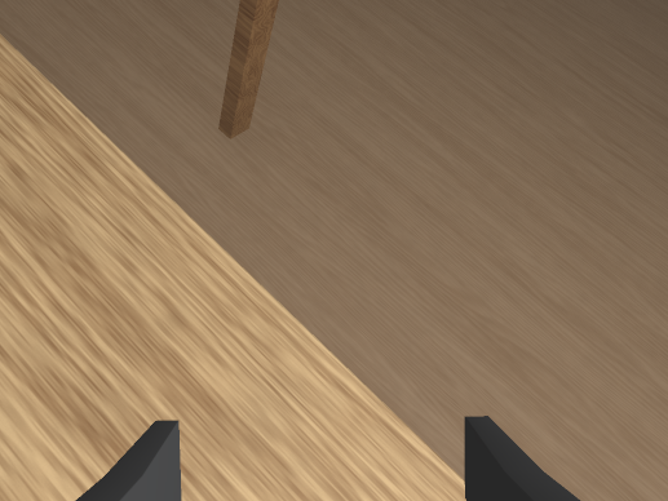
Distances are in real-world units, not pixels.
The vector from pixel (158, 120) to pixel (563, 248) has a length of 1.46 m.
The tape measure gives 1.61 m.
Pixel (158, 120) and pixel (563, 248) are 1.61 m apart.
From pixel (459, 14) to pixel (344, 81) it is 1.02 m.
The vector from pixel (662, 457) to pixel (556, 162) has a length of 1.24 m.
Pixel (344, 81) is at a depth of 2.3 m.
